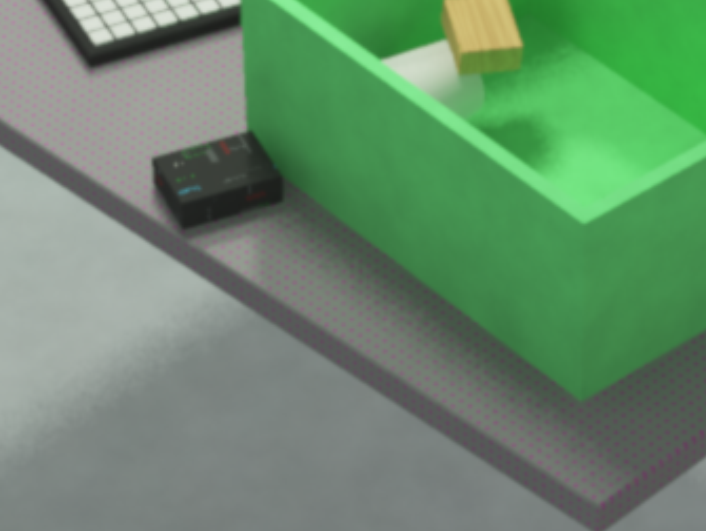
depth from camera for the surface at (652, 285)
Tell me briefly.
Seen from the camera, the surface at (652, 285) lies at a depth of 3.23 m.
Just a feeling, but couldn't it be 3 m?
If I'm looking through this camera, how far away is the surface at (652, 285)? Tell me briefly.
The z-distance from the camera to the surface at (652, 285) is 3.23 m.
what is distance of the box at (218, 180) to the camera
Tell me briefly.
The camera is separated from the box at (218, 180) by 3.42 m.
